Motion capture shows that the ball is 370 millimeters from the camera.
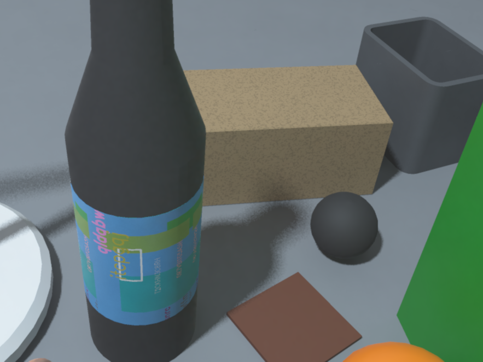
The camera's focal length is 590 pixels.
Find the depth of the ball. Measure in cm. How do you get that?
Distance: about 37.0 cm (as stated)
Answer: 37.0 cm
